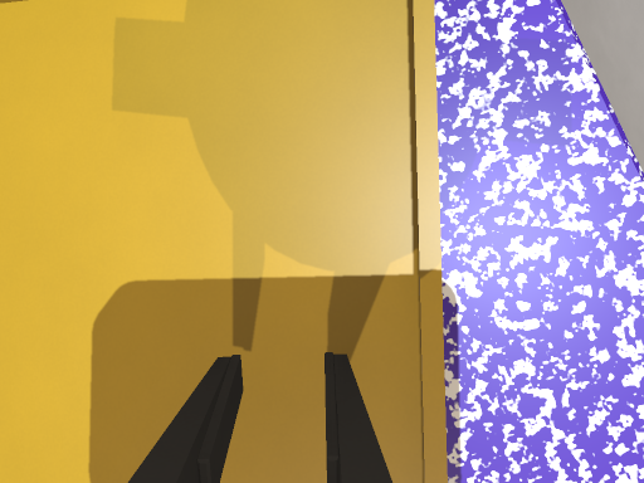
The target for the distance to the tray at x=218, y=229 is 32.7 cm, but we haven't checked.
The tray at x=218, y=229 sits 13.8 cm from the camera.
